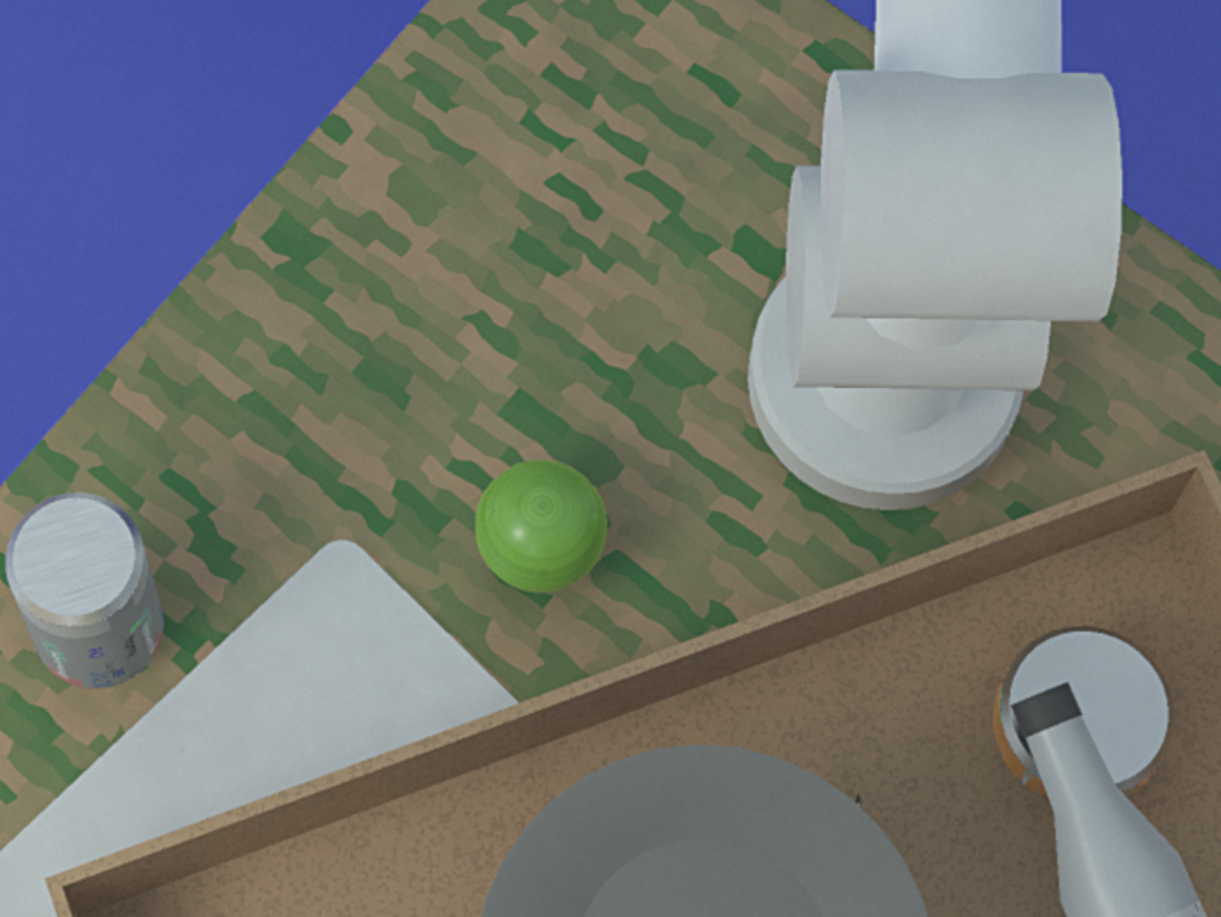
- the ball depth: 173 centimeters
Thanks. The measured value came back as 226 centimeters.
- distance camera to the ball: 226 centimeters
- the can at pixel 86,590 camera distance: 217 centimeters
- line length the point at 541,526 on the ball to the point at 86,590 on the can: 30 centimeters
